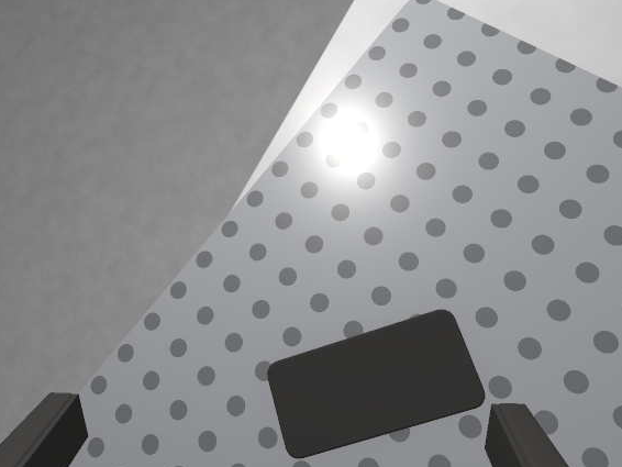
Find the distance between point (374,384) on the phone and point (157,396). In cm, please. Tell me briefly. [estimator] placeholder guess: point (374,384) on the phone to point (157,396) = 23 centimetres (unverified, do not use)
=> Straight line: 17.3 centimetres.
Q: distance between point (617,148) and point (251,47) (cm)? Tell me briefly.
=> About 143.1 centimetres.
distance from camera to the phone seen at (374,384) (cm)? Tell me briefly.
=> 32.7 centimetres from the camera.
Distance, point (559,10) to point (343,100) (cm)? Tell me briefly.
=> Looks like 19.2 centimetres.
